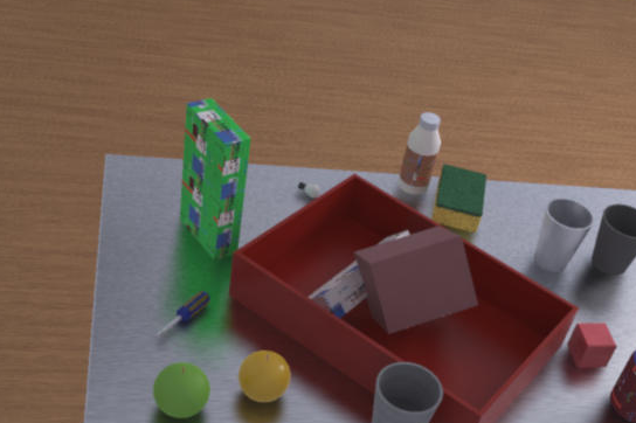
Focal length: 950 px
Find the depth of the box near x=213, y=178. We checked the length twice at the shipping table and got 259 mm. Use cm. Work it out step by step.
Actual size ~ 25.9 cm, as given
Edge pixels: (210, 255), (219, 106)
Size in pixels = sqrt((219 - 210)**2 + (255 - 106)**2) = 149 px
Distance = focal length * actual size / size in pixels = 950 * 25.9 / 149 = 165.1 cm
